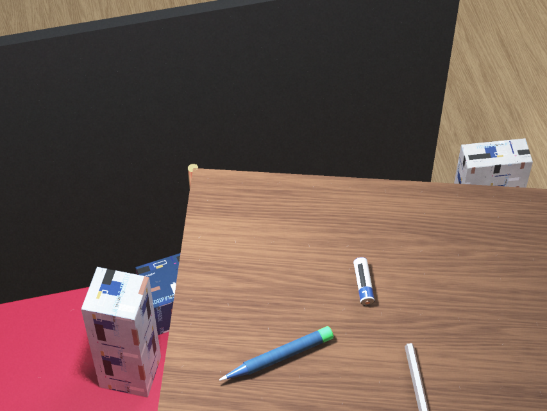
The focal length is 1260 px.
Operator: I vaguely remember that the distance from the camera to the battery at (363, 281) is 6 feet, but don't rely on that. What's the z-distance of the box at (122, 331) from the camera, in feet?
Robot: Roughly 5 feet.
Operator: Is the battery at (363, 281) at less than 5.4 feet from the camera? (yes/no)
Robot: yes
